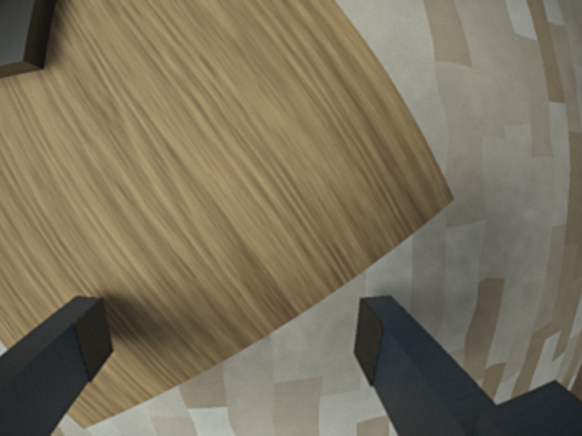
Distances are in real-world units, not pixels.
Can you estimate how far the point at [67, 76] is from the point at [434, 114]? 5.4 inches
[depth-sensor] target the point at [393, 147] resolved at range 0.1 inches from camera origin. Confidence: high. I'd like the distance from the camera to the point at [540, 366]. 6.1 inches
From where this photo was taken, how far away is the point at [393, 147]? Roughly 4.3 inches. The 0.1 inches figure must have the wrong number or unit.
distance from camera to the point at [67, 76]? 3.3 inches
